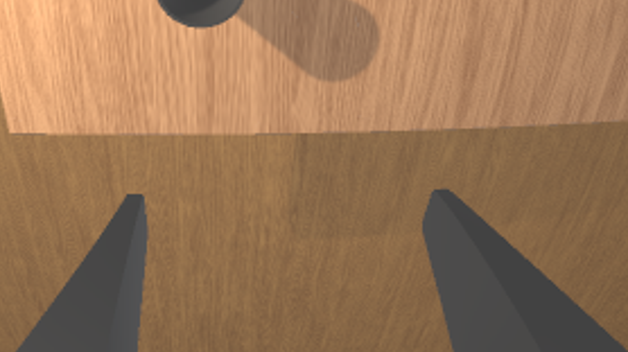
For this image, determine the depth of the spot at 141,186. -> 151.8 centimeters.
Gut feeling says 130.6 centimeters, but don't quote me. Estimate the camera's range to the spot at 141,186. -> 151.8 centimeters.
